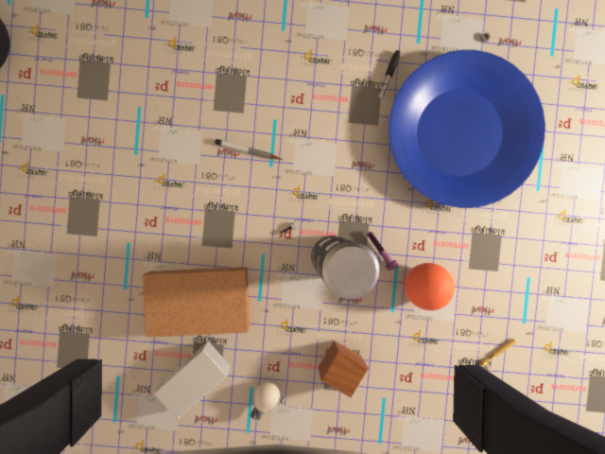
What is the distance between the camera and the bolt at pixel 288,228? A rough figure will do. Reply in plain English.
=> Close to 0.47m.
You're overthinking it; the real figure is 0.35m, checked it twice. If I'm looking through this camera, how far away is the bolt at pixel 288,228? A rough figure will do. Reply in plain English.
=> 0.35m, going by the figure you gave.
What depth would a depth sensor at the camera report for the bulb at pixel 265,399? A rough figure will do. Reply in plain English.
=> That's 0.33m.
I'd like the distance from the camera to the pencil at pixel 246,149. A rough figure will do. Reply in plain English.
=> 0.34m.
